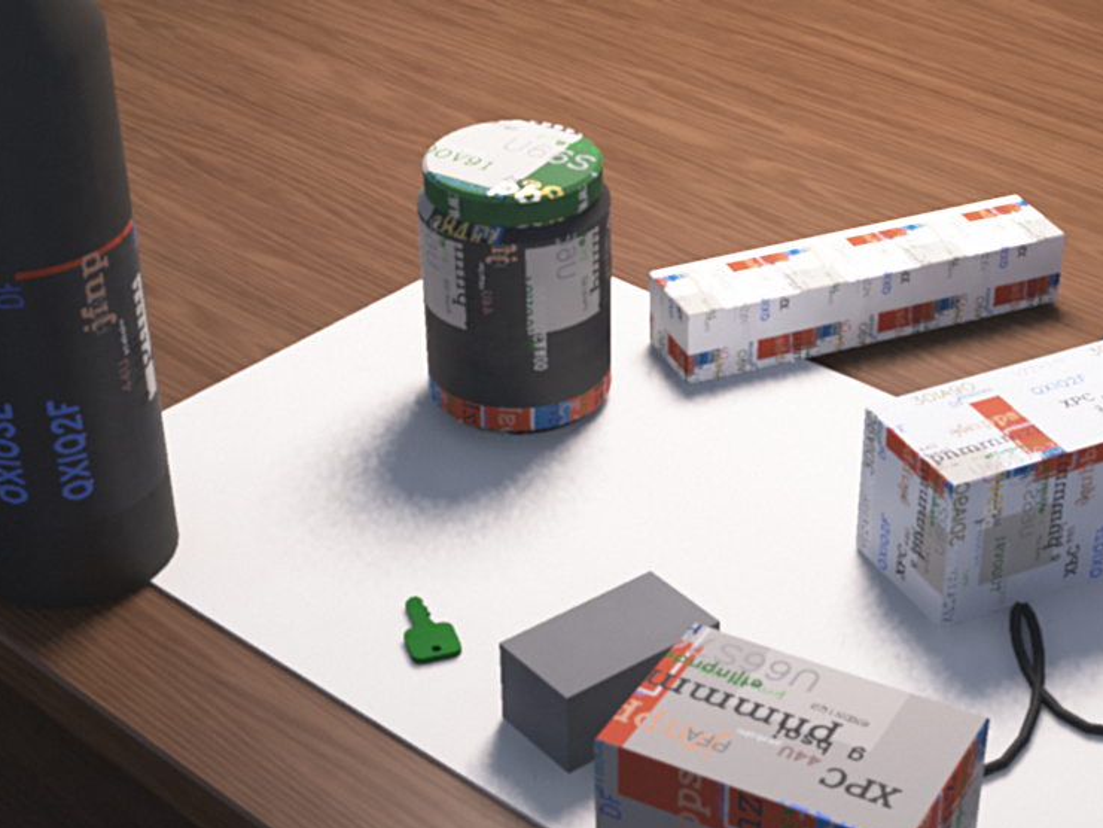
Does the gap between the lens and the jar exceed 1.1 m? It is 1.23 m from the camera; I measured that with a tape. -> Yes.
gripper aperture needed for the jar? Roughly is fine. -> Around 0.11 m.
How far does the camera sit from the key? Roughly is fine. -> Around 1.14 m.
